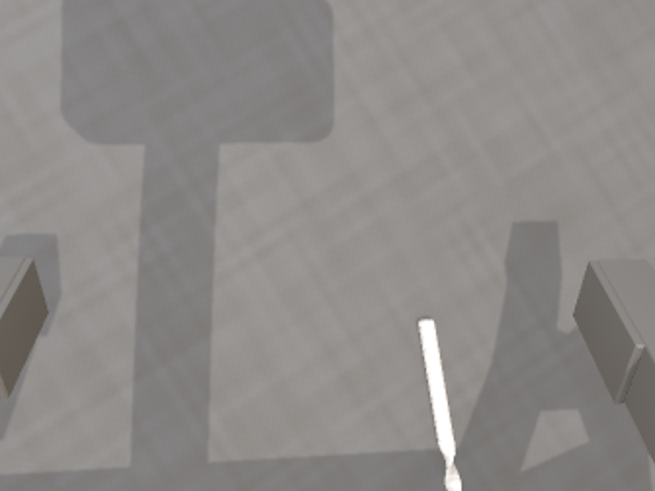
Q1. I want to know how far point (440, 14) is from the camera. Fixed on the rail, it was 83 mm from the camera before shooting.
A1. 83 mm.

